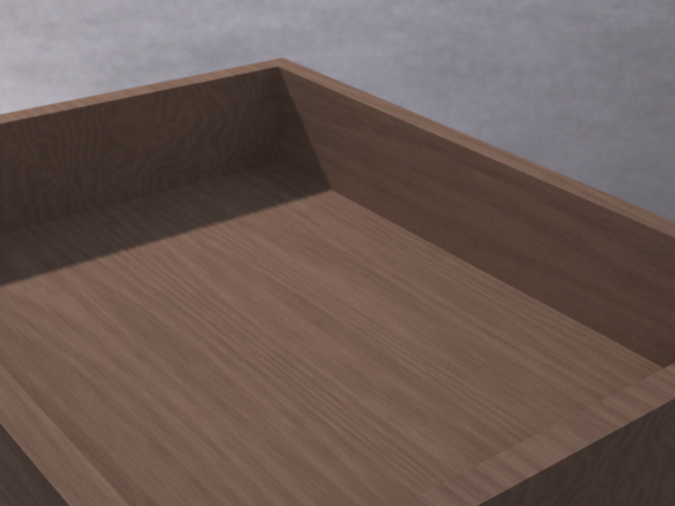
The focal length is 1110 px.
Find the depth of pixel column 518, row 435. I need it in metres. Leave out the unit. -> 0.229
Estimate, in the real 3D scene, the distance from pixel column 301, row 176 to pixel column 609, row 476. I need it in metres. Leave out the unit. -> 0.185
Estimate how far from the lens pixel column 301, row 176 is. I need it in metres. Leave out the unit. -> 0.348
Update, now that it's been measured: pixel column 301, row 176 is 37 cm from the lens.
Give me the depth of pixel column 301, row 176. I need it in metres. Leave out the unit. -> 0.37
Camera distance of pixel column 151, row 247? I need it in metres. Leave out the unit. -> 0.32
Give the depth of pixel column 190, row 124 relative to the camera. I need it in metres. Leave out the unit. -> 0.352
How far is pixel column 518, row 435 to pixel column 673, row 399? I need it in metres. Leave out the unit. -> 0.052
